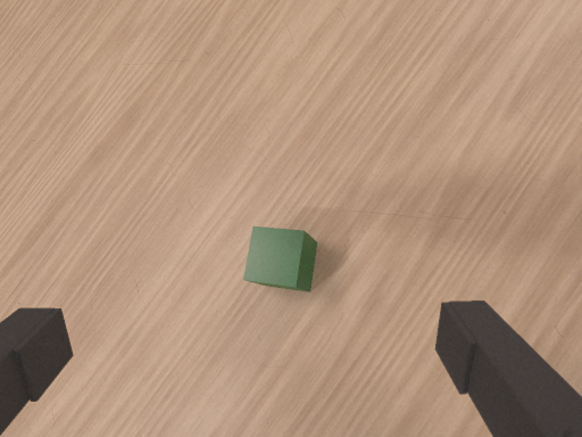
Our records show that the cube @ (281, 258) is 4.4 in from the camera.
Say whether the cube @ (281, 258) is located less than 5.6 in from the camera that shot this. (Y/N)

Y

